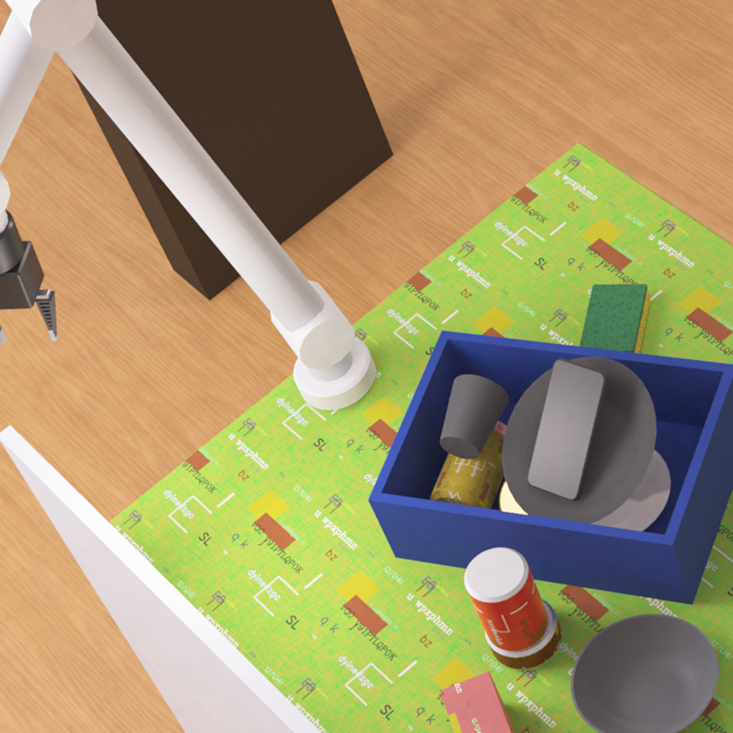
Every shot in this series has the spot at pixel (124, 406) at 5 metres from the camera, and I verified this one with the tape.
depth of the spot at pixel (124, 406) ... 5 metres
